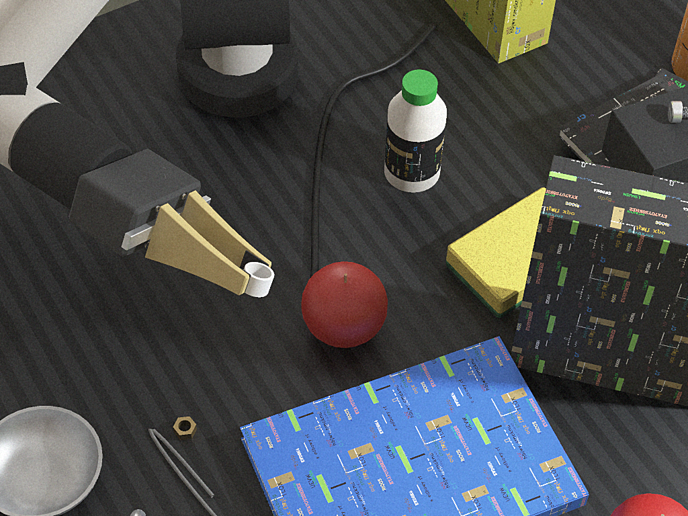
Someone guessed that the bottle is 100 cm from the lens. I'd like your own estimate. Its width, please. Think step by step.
Distance from the camera ≈ 128.3 cm
Endpoints: (387, 128), (444, 133)
Span in pixels = √((444 − 387)² + (133 − 128)²) = 57 px
Focal length ≈ 1480 px
Real span = distance from the camera × span in pixels / focal length = 128.3 × 57 / 1480 = 4.9 cm
